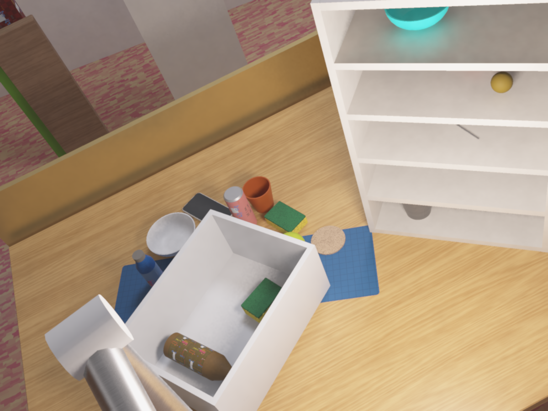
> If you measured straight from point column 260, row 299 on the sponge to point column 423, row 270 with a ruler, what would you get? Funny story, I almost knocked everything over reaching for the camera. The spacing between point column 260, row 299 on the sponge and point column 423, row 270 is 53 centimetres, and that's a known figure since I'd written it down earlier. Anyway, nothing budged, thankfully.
53 centimetres
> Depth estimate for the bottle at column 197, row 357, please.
190.6 centimetres.
